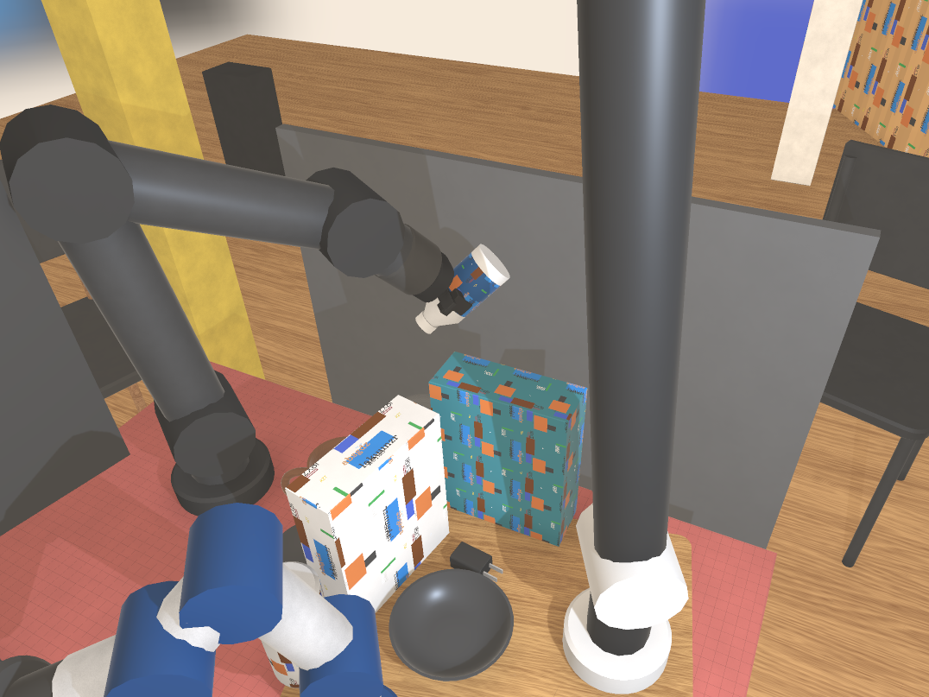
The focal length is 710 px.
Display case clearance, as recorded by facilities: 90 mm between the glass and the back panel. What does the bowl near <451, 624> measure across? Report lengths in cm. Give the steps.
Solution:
Distance ≈ 72.5 cm
Edge pixels: (388, 625), (513, 625)
Span in the image = 513 - 388 = 125 px
Real span = distance · span in the image / focal length = 72.5 · 125 / 710 = 12.8 cm
